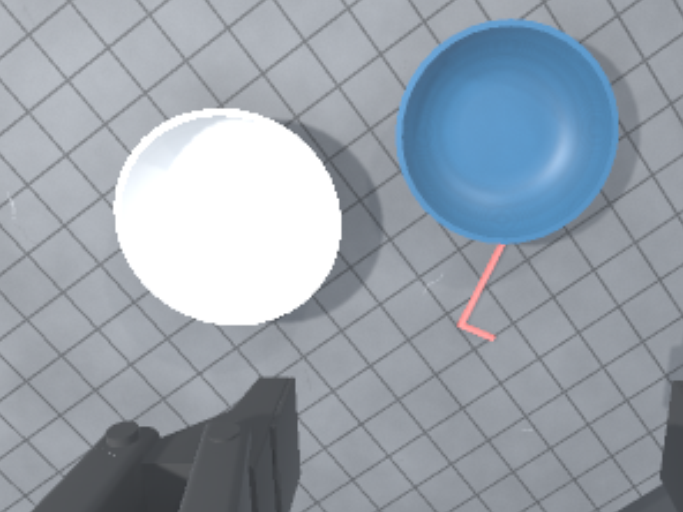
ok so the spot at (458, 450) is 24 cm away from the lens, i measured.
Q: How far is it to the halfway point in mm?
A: 120 millimeters
